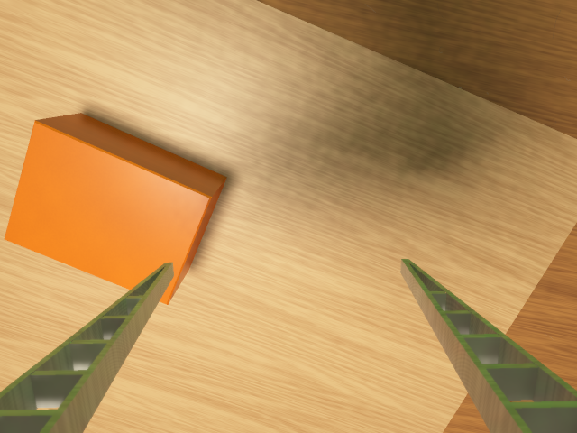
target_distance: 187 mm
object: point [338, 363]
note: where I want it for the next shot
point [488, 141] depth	236 mm
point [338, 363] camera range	283 mm
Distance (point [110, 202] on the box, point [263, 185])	82 mm
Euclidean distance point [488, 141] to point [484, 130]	6 mm
